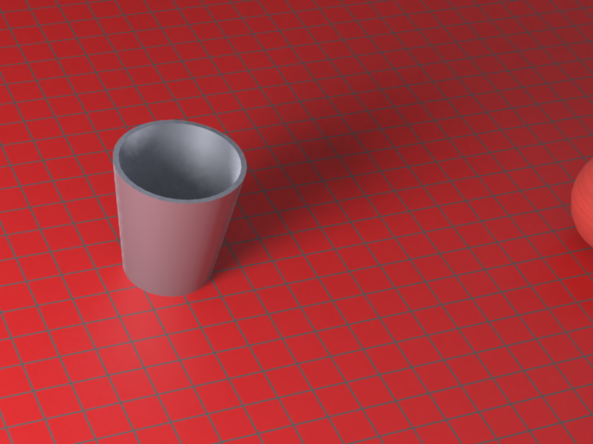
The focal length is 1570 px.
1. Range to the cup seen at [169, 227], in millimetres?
818 millimetres
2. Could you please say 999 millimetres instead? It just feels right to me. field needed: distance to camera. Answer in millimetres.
818 millimetres
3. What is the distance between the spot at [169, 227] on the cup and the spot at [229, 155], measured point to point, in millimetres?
59 millimetres
